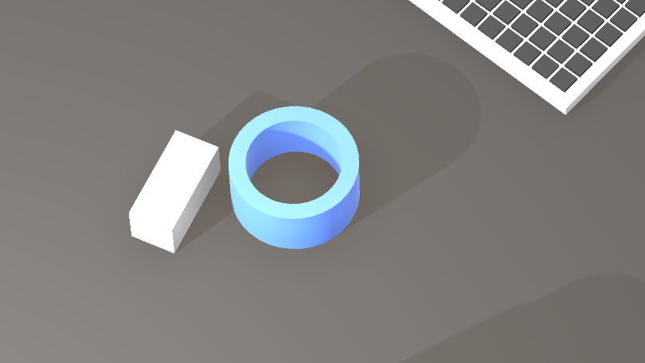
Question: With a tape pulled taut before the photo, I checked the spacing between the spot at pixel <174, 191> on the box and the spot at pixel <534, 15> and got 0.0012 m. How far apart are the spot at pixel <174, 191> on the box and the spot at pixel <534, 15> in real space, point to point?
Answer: About 0.34 m, going by the photo. Is 0.0012 m a typo?

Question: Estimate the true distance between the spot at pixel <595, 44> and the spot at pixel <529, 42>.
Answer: about 0.05 m

